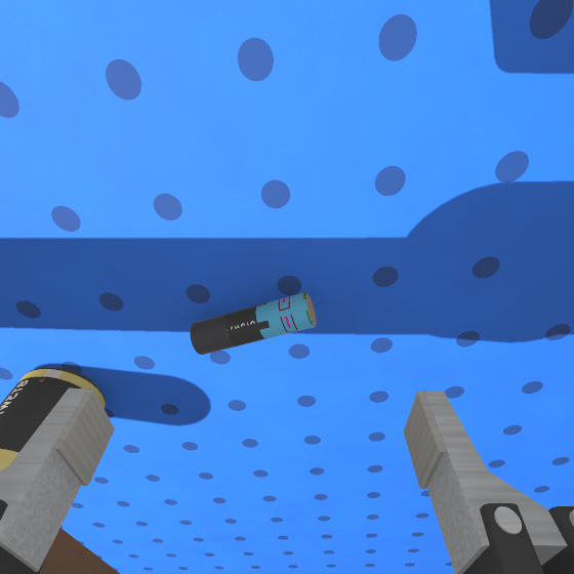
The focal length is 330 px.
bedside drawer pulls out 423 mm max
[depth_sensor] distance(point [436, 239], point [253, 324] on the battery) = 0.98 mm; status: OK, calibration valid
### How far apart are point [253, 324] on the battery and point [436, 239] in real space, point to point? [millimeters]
About 97 mm, going by the photo. Is 0.98 mm a typo?

